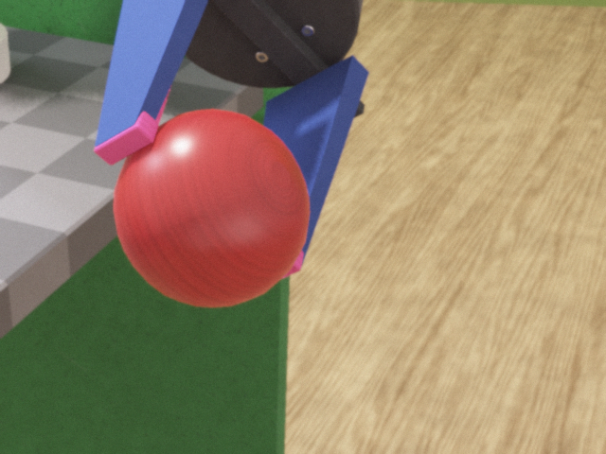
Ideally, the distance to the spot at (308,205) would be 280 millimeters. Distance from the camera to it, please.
360 millimeters.
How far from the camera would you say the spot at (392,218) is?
2330 millimeters.
